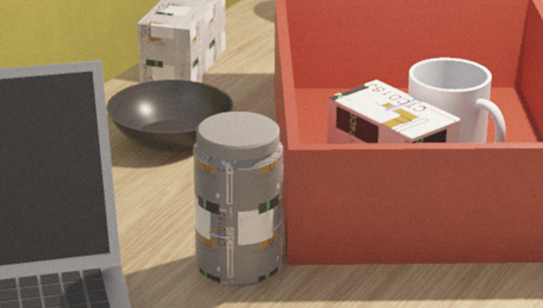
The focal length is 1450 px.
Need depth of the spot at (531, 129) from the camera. about 1.6 meters
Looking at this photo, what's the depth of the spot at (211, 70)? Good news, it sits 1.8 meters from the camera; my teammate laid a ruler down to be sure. 1.8 meters
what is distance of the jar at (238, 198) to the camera about 1.3 meters
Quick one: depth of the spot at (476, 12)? about 1.71 meters
